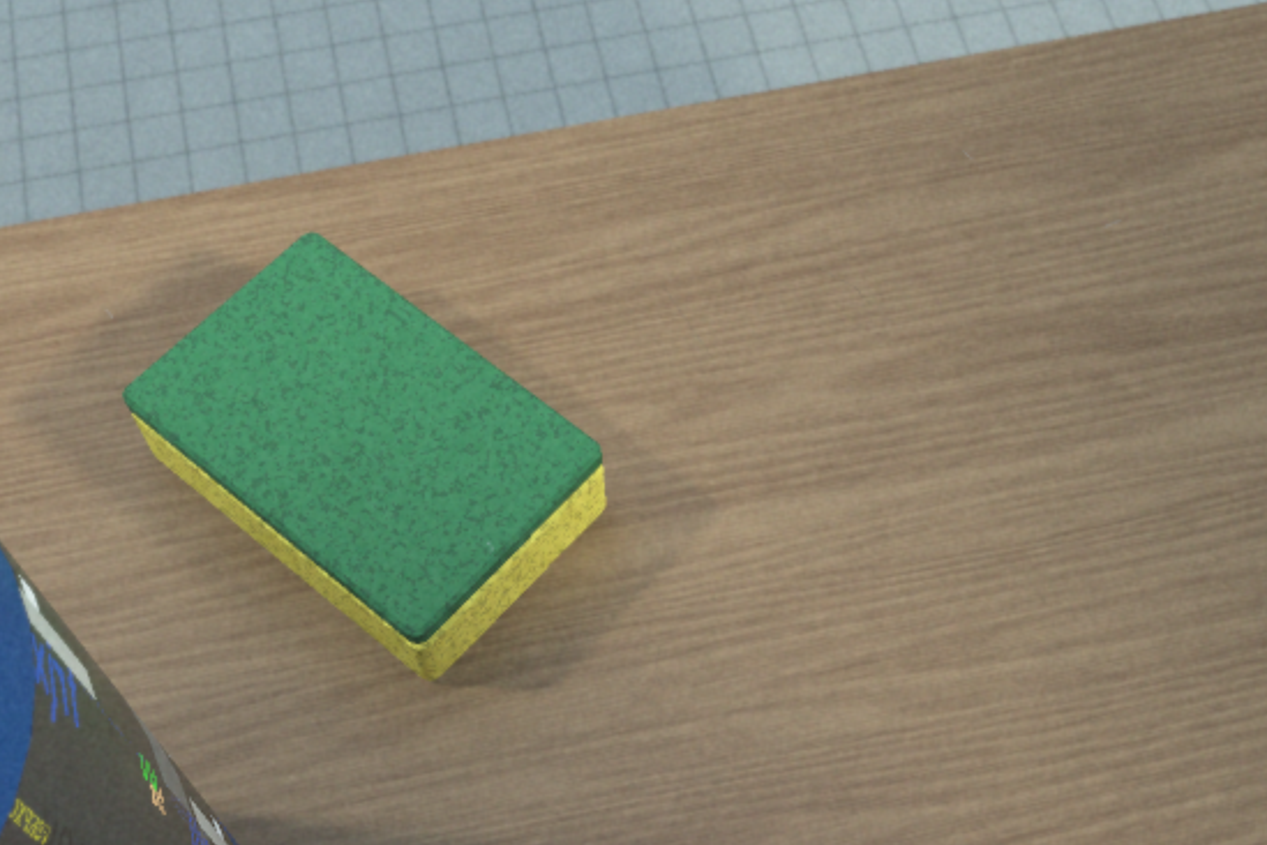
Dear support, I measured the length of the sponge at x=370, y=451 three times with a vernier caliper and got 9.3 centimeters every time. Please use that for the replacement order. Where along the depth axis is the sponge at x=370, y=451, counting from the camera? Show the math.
Actual size = 9.3 cm (as stated)
Endpoints: (212, 313), (533, 580)
Size in pixels = sqrt((533 - 212)**2 + (580 - 313)**2) = 418 px
Focal length ~ 1700 px
Depth = focal length * actual size / size in pixels = 1700 * 9.3 / 418 = 37.8 cm
